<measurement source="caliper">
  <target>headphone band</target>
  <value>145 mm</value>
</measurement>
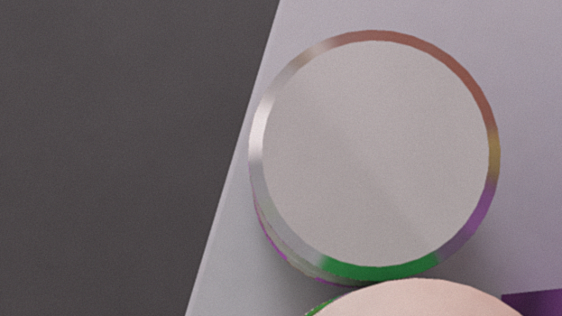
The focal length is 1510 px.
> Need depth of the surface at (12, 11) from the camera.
1188 mm
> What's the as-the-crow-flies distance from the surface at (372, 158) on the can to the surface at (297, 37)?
125 mm
